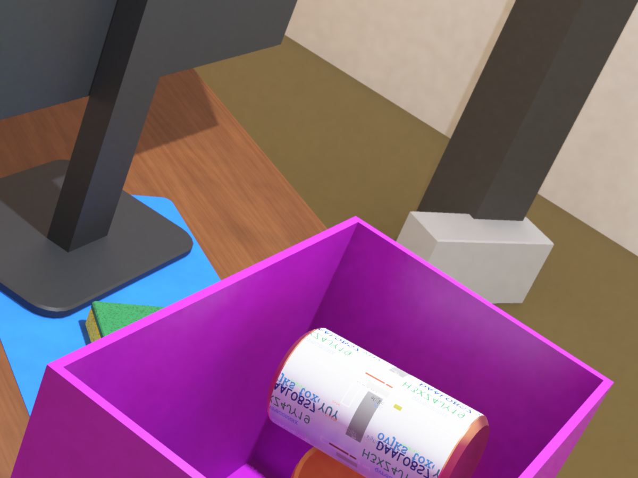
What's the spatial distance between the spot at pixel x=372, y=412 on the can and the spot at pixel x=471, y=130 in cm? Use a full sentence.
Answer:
The segment joining the spot at pixel x=372, y=412 on the can and the spot at pixel x=471, y=130 has a length of 256.8cm.
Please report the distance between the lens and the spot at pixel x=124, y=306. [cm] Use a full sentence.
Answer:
The distance from the camera to the spot at pixel x=124, y=306 is 95.7cm.
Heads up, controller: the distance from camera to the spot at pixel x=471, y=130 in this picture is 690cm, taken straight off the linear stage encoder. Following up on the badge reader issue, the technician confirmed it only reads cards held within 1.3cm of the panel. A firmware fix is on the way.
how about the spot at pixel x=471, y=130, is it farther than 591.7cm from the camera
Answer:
Yes
